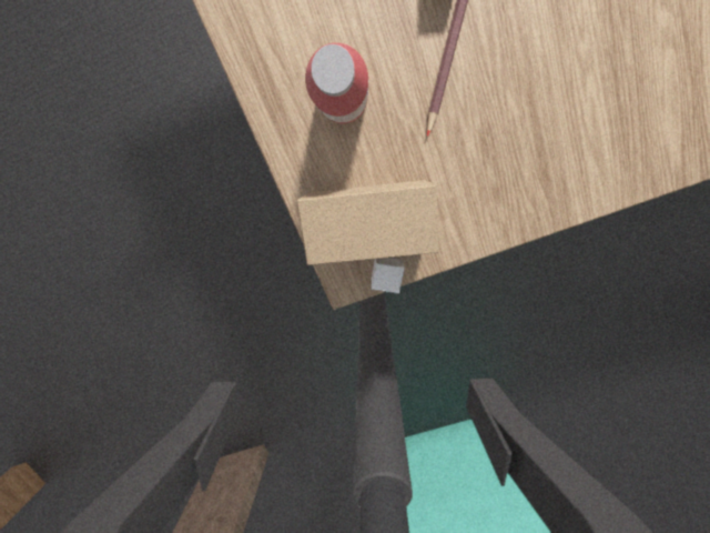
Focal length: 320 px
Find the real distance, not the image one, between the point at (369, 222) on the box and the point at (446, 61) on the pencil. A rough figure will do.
Straight-line distance, the point at (369, 222) on the box to the point at (446, 61) on the pencil: 17 cm.
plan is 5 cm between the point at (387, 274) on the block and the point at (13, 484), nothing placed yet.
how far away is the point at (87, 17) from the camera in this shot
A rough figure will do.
The camera sees the point at (87, 17) at a depth of 98 cm.
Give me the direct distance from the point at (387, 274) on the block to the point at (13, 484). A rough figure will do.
Measured in 3D, the distance from the point at (387, 274) on the block to the point at (13, 484) is 226 cm.
